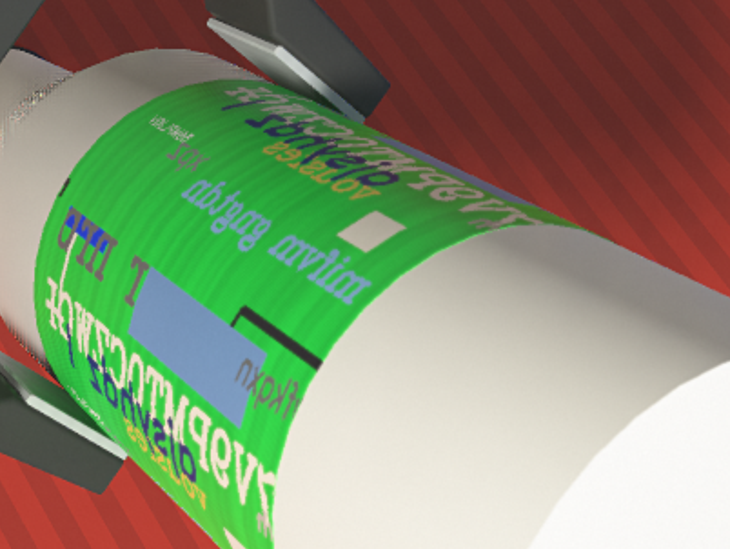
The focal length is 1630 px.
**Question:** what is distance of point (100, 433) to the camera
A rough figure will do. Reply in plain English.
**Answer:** It's 24 cm away.

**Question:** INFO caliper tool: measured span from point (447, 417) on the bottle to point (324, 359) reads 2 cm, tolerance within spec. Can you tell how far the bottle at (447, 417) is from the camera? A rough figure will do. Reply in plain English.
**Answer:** 15 cm.

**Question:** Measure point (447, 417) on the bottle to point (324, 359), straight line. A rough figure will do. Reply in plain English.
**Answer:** It's 2 cm, as stated.

